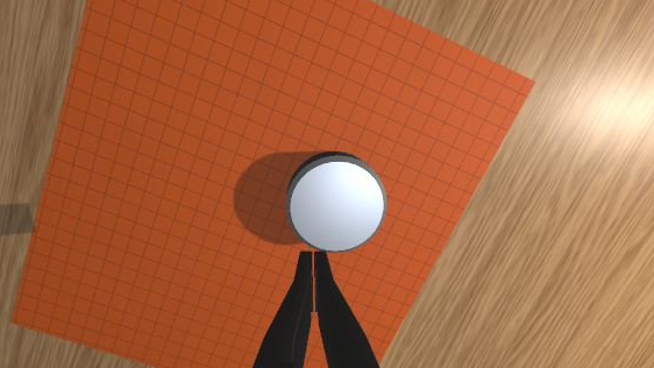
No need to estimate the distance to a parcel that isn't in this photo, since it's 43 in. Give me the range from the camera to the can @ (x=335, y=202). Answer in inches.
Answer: 10.5
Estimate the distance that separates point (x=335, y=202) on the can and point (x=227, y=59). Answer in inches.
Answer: 5.8
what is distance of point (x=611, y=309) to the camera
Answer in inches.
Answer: 14.1
